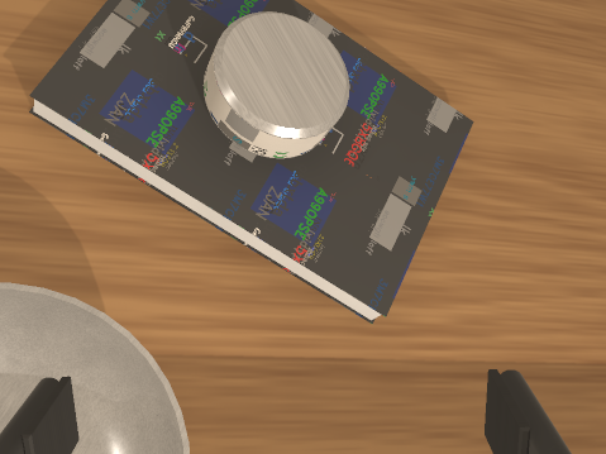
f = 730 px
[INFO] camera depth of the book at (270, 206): 44 cm
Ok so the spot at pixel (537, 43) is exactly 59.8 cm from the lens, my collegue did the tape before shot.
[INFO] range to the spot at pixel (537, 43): 59.8 cm
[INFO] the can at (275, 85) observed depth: 42.9 cm
